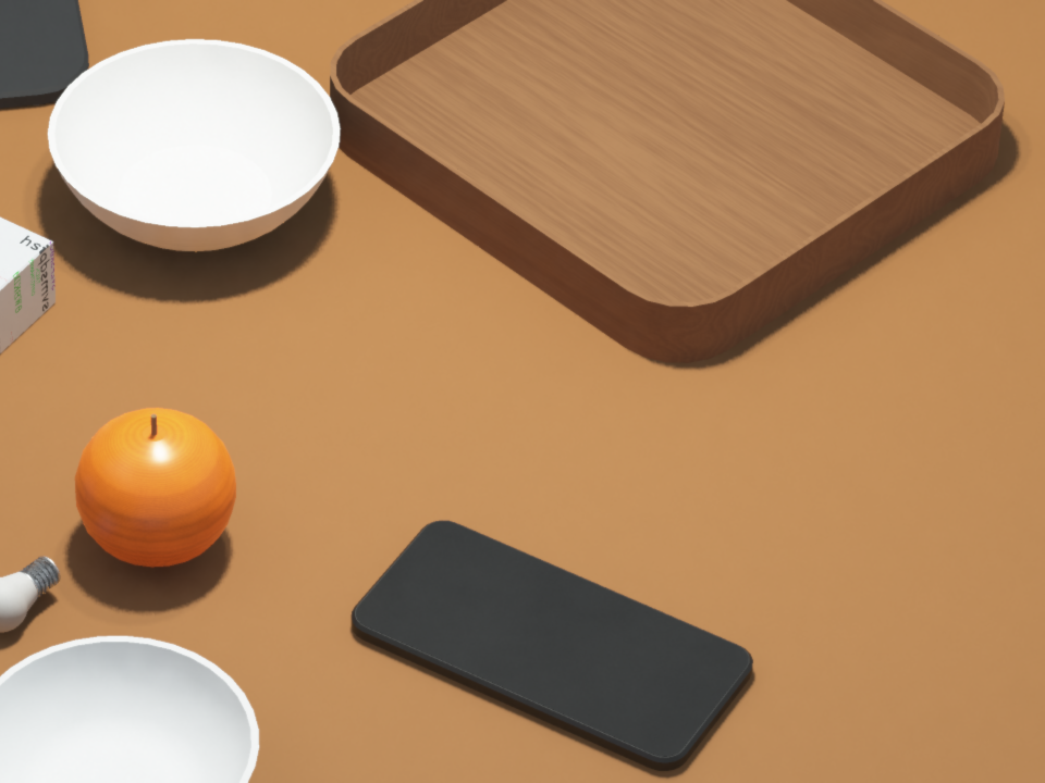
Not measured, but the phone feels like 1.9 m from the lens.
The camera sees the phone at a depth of 2.1 m.
